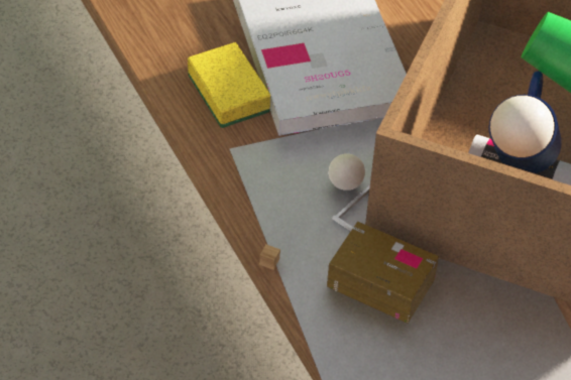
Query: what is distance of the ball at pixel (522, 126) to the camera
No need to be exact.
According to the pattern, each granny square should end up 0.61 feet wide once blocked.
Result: Approximately 5 feet.
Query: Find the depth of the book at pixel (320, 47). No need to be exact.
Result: Roughly 6 feet.
